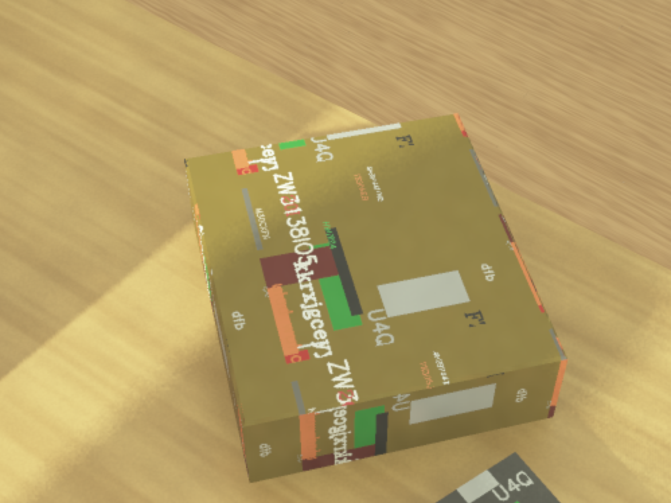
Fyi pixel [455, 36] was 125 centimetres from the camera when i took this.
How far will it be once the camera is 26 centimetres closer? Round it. 99 centimetres.
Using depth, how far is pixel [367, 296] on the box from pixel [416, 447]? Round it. 4 centimetres.
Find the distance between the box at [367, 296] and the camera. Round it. 27 centimetres.
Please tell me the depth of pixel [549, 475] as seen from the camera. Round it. 27 centimetres.
